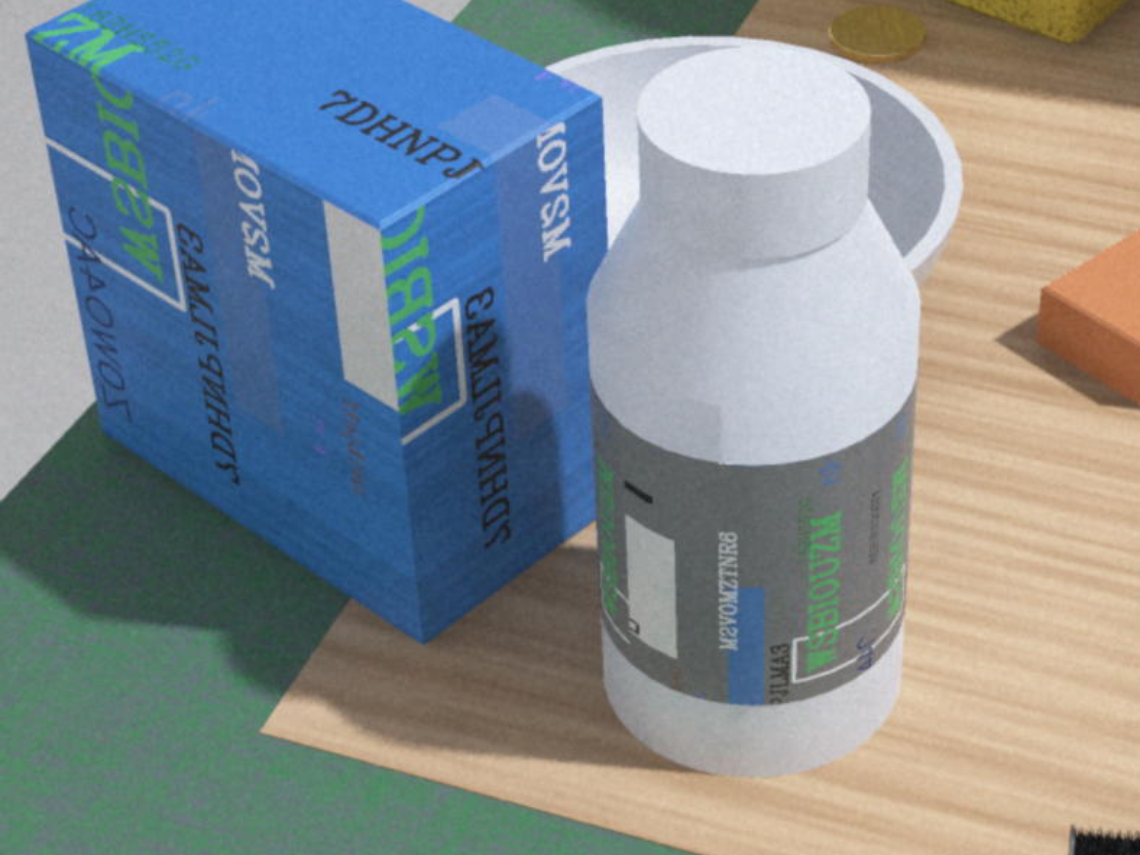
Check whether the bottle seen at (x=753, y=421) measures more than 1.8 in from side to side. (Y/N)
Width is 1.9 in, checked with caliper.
Y.
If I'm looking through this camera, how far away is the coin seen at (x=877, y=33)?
23.5 in.
